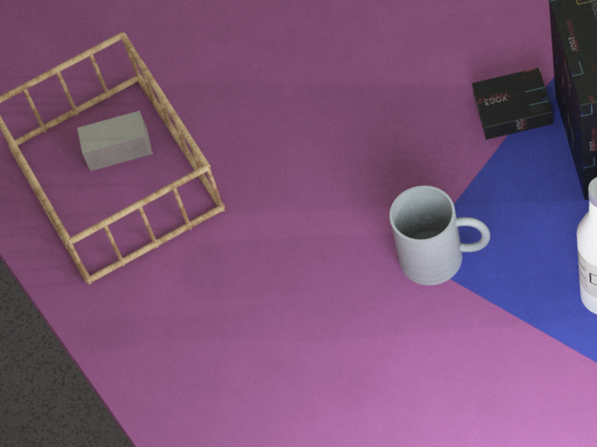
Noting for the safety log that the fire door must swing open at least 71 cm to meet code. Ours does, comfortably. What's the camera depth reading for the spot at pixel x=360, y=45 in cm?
245
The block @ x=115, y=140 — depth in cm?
238
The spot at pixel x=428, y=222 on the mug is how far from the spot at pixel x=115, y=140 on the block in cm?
41
